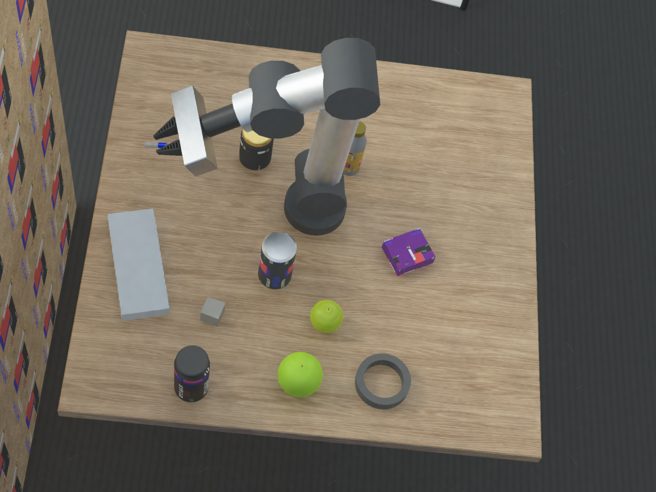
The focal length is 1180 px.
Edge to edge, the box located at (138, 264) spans 0.09 m.
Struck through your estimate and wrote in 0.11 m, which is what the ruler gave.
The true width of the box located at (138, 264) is 0.11 m.
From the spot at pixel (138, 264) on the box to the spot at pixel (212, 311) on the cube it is 0.21 m.
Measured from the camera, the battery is 2.62 m away.
